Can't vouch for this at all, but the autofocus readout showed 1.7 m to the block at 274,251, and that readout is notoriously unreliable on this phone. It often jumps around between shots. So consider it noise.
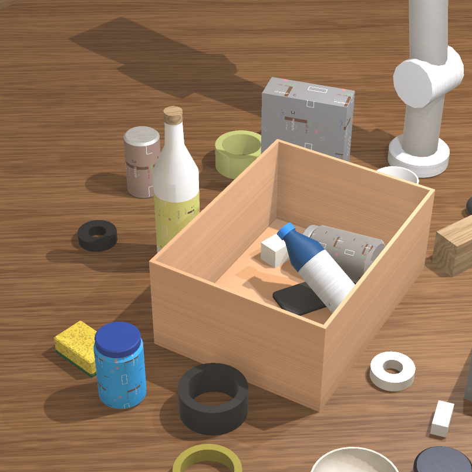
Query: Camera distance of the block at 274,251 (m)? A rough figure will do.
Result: approximately 1.9 m
